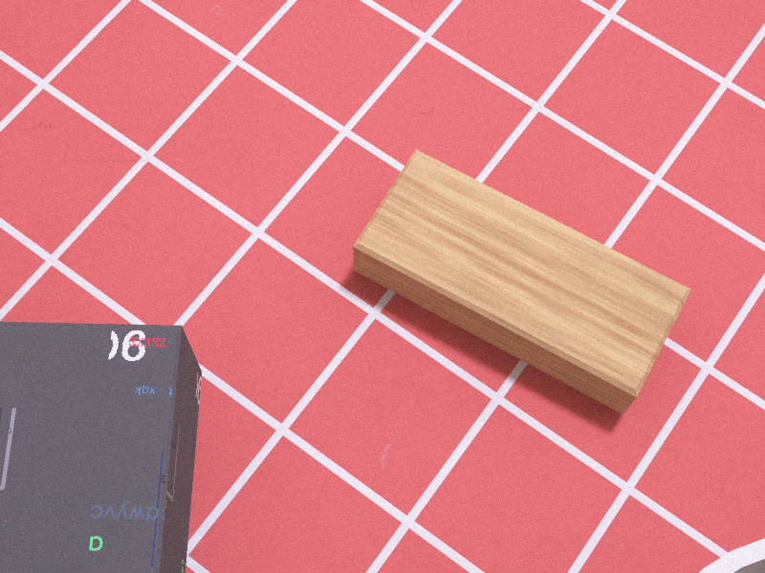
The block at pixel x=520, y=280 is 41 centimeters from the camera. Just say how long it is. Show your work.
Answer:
Depth = 41.0 cm (your figure)
Opposite edges: (380, 203), (658, 352)
Size in pixels = √((658 − 380)² + (352 − 203)²) = 315 px
Focal length ≈ 1130 px
Real size = depth × size in pixels ÷ focal length = 41.0 × 315 ÷ 1130 = 11.4 cm
